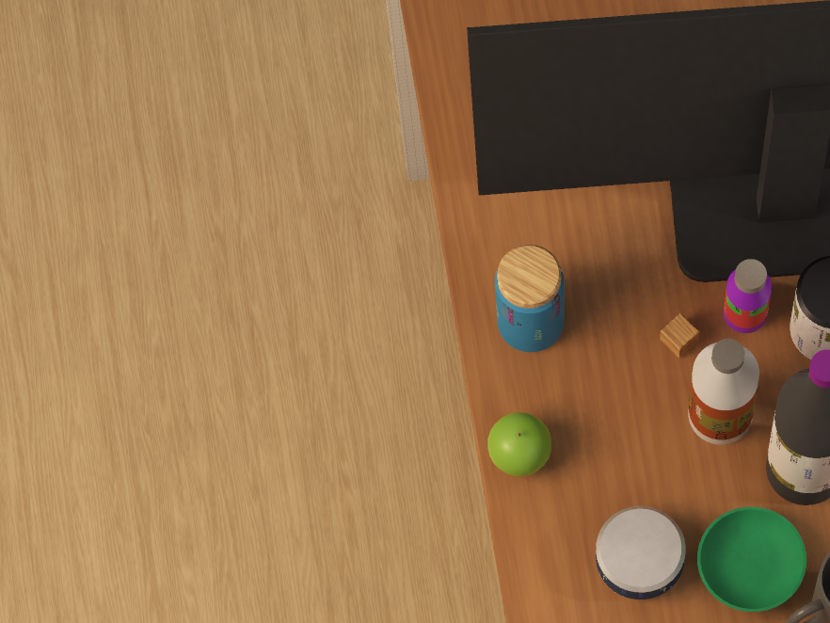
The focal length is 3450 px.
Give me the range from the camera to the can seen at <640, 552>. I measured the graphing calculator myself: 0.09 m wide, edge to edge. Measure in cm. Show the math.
Physical size ≈ 8.4 cm
Edges: (596, 552), (685, 552)
Apparent size = 685 − 596 = 89 px
Depth = focal length × physical size ÷ apparent size = 3450 × 8.4 ÷ 89 = 325.6 cm
